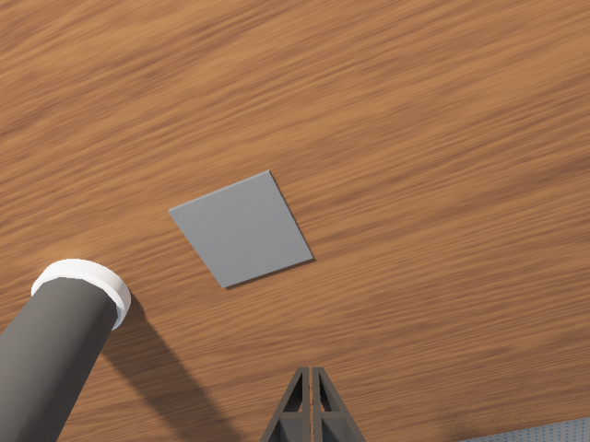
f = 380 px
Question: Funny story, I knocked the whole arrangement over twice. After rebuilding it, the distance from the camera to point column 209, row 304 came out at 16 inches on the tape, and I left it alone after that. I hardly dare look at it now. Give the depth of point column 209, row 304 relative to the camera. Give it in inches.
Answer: 16

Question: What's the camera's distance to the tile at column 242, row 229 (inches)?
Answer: 13.7

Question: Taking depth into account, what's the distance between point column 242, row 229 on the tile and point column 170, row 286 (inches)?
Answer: 4.3

